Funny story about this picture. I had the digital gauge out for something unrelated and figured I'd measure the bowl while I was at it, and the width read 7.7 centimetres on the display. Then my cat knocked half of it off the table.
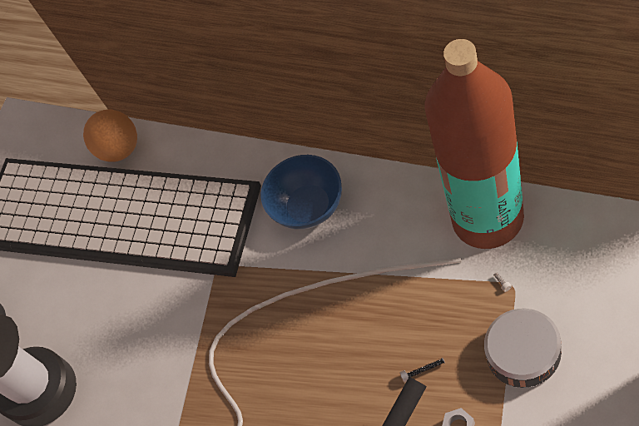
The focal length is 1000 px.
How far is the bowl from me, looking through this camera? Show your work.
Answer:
Actual span = 7.7 cm (given)
Edge pixels: (265, 210), (338, 174)
Apparent span = √((338 - 265)² + (210 - 174)²) = 81 px
Depth = focal length · actual span / apparent span = 1000 · 7.7 / 81 = 95.1 cm
